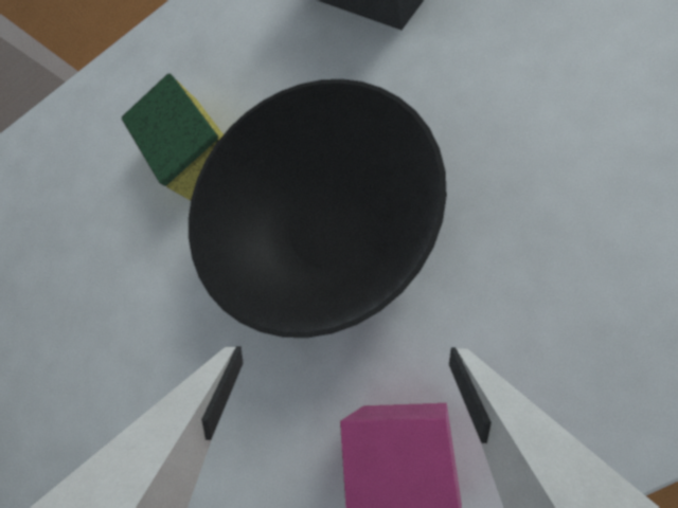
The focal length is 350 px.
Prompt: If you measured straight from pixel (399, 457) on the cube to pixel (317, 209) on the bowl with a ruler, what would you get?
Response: Roughly 6.3 inches in a straight line.

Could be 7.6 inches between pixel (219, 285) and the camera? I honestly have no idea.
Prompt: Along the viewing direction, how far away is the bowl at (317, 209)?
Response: It's 9.8 inches away.

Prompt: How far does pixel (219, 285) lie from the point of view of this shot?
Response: About 8.2 inches from the camera.

